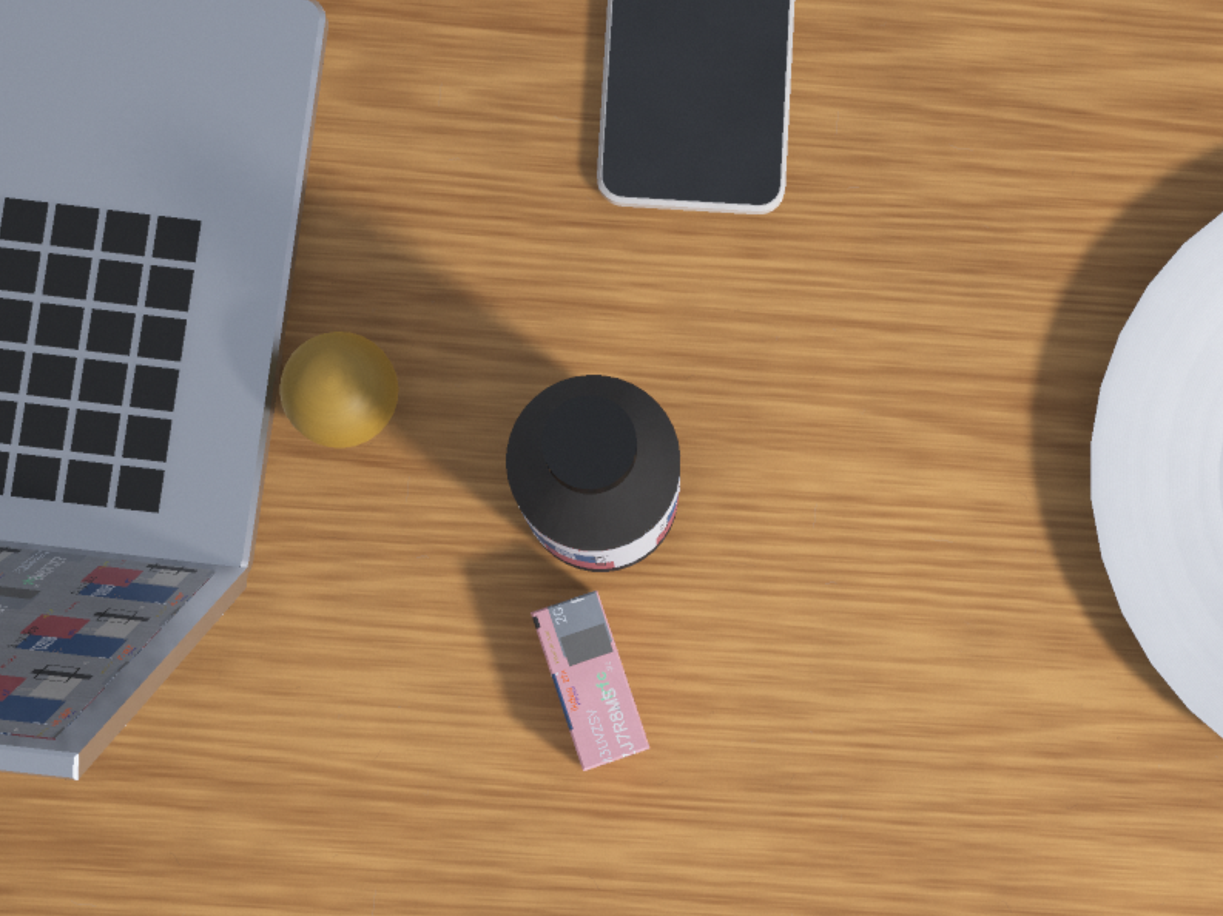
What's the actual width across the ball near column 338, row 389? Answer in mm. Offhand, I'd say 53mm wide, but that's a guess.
42
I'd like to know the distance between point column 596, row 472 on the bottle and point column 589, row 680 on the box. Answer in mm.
127
